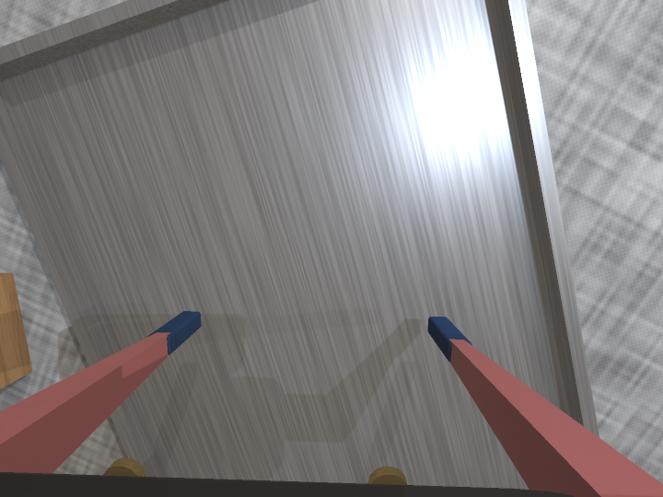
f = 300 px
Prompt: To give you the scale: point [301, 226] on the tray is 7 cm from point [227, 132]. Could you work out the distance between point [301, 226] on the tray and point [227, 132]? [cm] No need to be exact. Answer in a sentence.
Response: Point [301, 226] on the tray and point [227, 132] are 7 cm apart.

